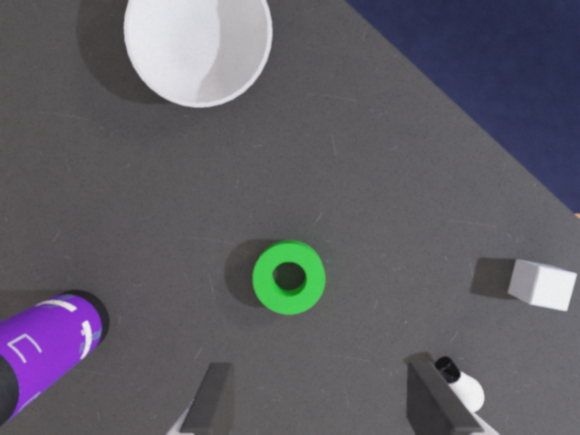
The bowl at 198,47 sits 31.1 cm from the camera.
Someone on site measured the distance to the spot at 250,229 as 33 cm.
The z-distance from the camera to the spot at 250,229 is 33 cm.
